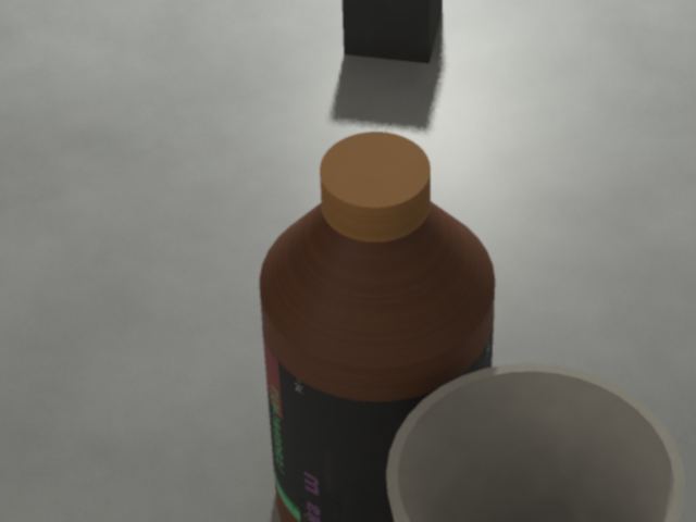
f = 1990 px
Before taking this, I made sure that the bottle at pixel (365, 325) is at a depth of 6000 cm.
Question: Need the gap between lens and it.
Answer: Roughly 54.3 cm. The 6000 cm figure must have the wrong number or unit.

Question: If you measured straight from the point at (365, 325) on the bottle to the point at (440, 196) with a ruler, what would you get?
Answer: 19.7 cm

